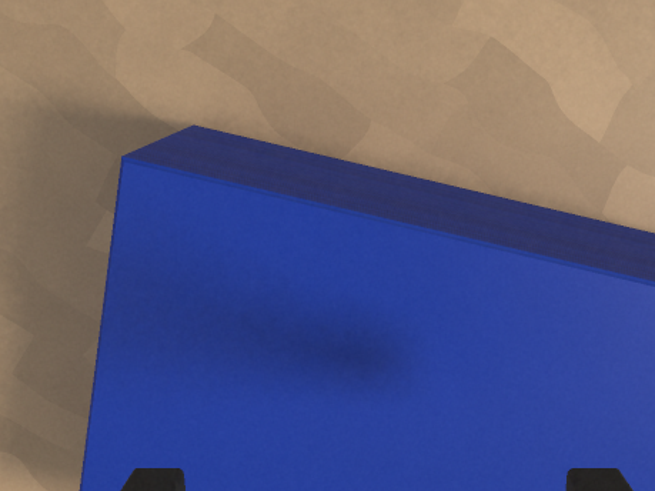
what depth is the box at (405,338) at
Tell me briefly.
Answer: Maybe 13.5 cm.
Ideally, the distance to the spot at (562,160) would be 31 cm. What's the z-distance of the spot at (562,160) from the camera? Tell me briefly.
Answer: Around 17 cm.
